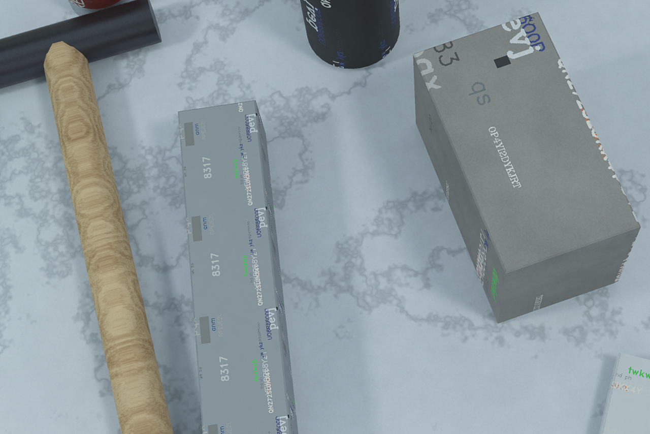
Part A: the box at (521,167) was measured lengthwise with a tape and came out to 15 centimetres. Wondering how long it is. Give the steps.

Physical size = 15.0 cm (from the question)
There's nothing to calculate: the length is 15.0 cm.
